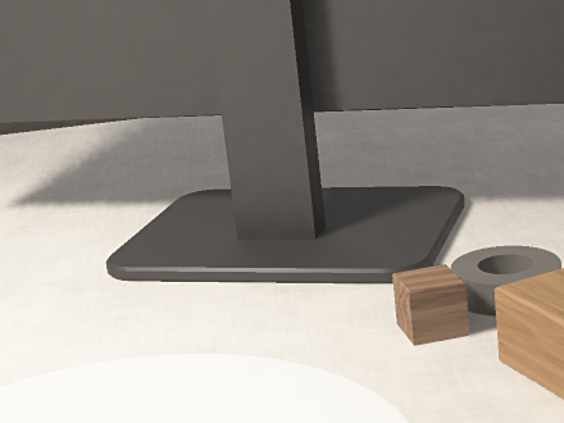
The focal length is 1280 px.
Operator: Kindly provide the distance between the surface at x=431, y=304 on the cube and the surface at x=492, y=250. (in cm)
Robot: 9.3
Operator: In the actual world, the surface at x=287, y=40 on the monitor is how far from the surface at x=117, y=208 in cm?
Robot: 25.6
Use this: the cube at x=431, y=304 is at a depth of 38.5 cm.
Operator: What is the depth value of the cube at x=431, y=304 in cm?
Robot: 38.5
